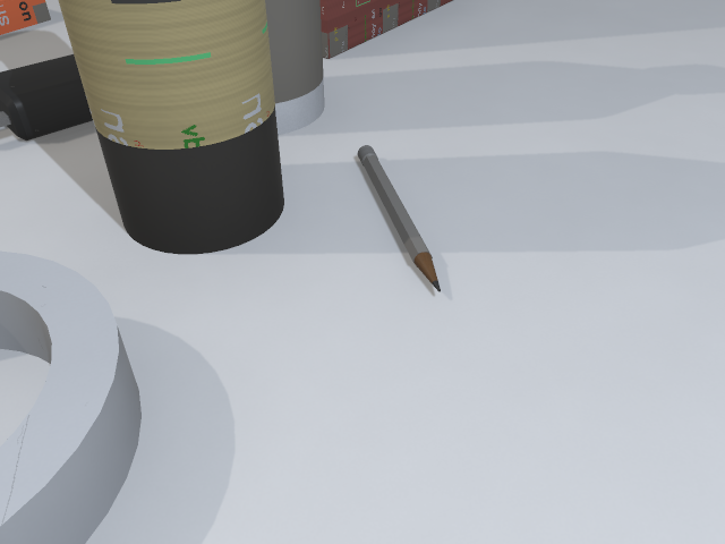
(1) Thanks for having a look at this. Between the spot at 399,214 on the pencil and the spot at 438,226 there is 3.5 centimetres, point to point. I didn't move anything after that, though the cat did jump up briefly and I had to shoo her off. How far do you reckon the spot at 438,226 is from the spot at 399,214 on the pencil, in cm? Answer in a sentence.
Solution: The straight-line distance between the spot at 399,214 on the pencil and the spot at 438,226 is 3.5 centimetres.
